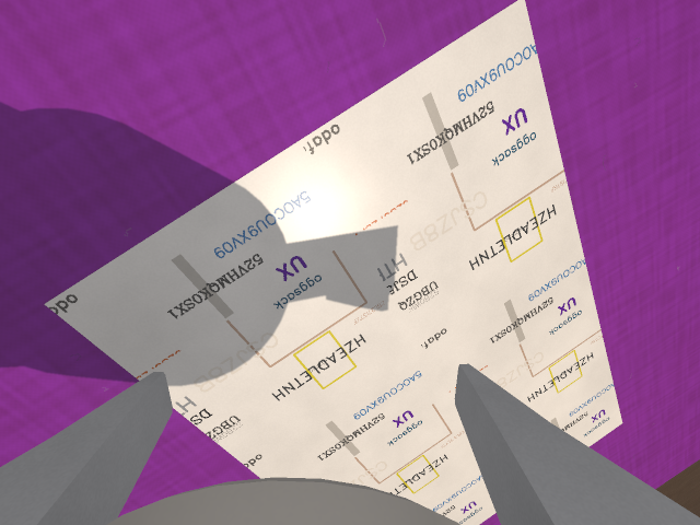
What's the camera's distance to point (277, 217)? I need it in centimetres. 14 cm.
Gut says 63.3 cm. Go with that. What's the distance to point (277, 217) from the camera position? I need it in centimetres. 14 cm.
